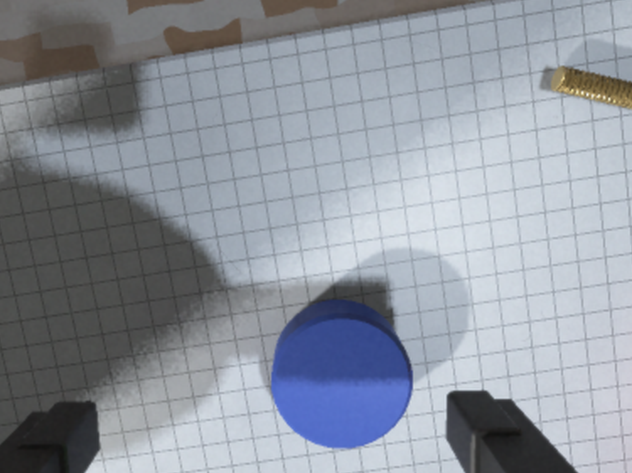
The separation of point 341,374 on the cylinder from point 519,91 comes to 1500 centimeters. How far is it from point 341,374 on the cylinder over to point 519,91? It looks closer to 10.5 centimeters, so I'd double-check that 1500 centimeters.
